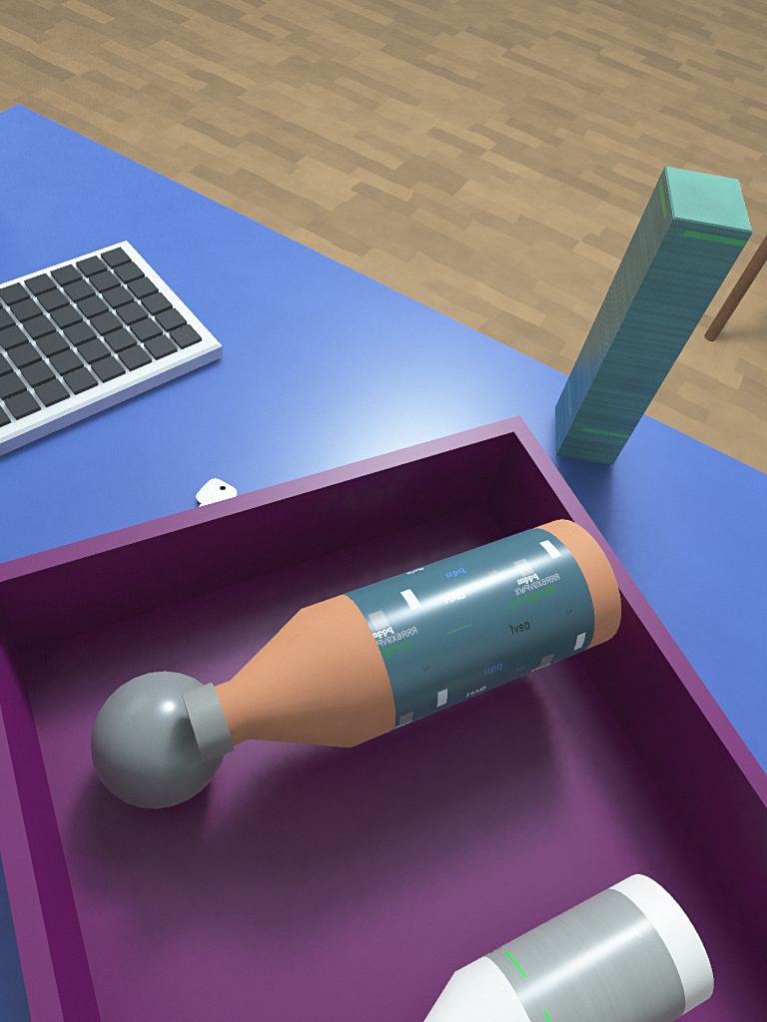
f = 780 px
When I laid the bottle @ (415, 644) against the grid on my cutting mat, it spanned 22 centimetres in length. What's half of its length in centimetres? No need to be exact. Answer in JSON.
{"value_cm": 11}
